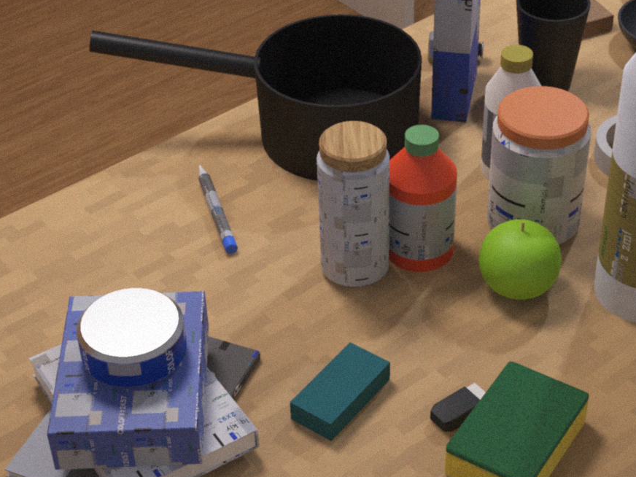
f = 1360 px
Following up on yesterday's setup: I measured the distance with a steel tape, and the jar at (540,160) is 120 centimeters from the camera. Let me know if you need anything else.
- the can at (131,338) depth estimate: 104.7 centimeters
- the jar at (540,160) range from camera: 120 centimeters
